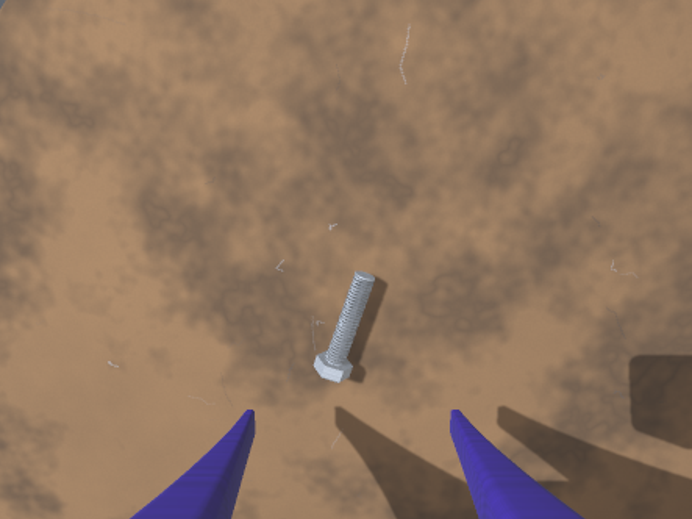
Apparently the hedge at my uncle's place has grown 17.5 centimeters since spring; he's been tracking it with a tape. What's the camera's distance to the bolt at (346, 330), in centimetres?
17.9 centimeters
